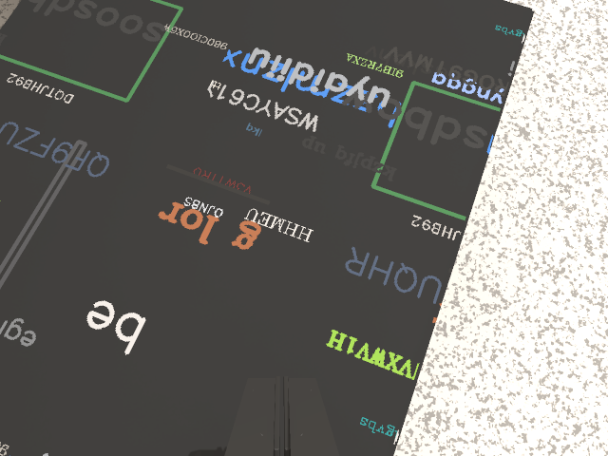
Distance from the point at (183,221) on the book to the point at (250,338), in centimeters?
About 3.9 cm
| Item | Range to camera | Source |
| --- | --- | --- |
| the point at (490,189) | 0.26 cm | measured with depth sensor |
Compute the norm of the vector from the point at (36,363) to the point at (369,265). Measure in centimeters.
About 9.2 cm
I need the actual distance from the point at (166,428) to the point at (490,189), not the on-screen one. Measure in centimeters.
About 13 cm
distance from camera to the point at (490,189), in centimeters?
0.26 cm can't be right. It looks like about 21.7 cm.
